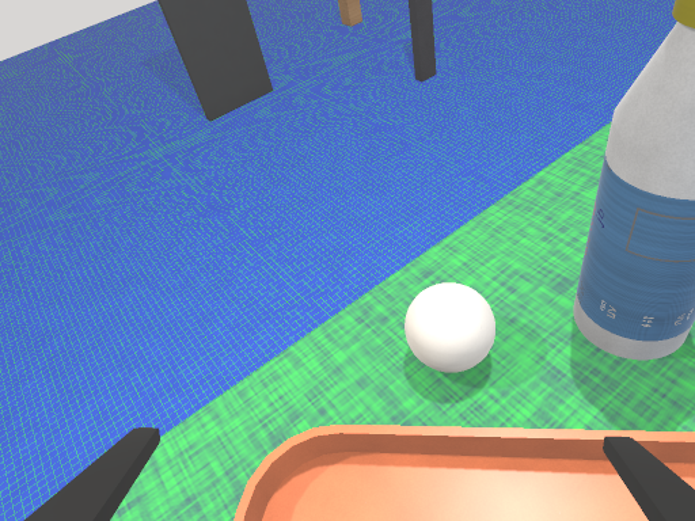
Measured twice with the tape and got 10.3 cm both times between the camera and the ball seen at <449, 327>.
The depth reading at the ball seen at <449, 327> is 10.3 cm.
